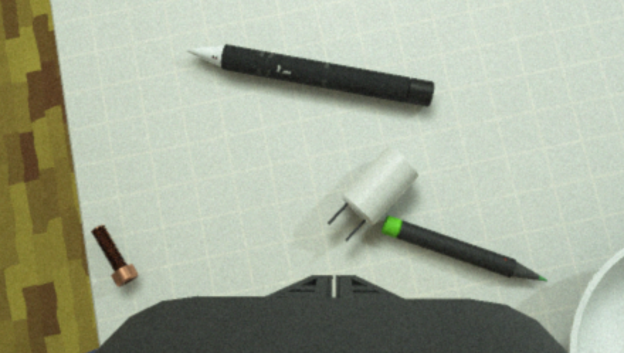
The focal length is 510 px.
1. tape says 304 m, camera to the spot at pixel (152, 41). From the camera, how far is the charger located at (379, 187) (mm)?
257 mm
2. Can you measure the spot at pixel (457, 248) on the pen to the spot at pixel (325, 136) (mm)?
95 mm
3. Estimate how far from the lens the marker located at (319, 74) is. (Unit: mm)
280 mm
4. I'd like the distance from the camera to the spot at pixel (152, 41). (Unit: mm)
That 304 m doesn't fit this picture. I'd estimate 304 mm.
